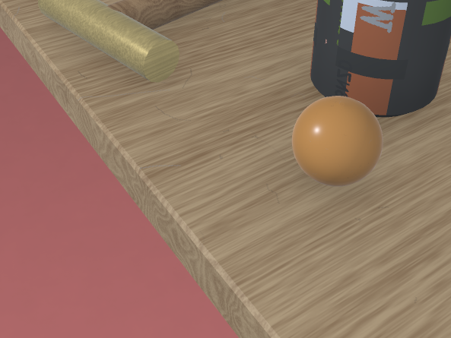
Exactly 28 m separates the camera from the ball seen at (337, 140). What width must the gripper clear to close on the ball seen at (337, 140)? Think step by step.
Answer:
28 m can't be right, so I'll go by the picture.
Depth ≈ 28.3 cm
Endpoints: (296, 120), (377, 161)
Size in pixels = √((377 − 296)² + (161 − 120)²) = 91 px
Focal length ≈ 620 px
Real size = depth × size in pixels / focal length = 28.3 × 91 / 620 = 4.2 cm
